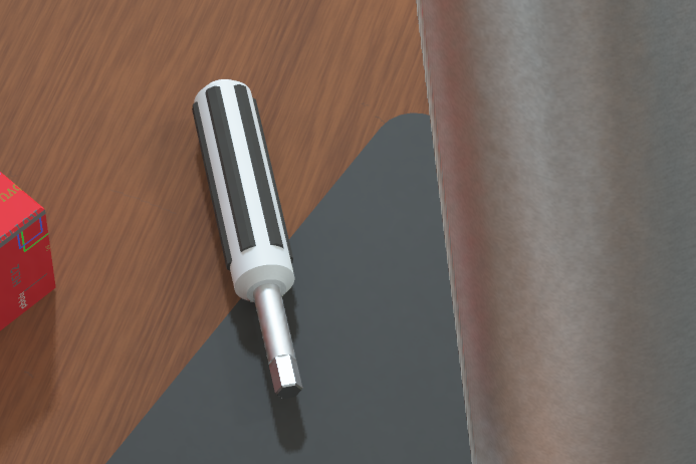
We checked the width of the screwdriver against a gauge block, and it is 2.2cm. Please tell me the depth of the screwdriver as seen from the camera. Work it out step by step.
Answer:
True size = 2.2 cm (from the question)
Edges: (222, 246), (286, 231)
Apparent size = √((286 - 222)² + (246 - 231)²) = 66 px
Focal length ≈ 2830 px
Depth = focal length × true size / apparent size = 2830 × 2.2 / 66 = 94.3 cm
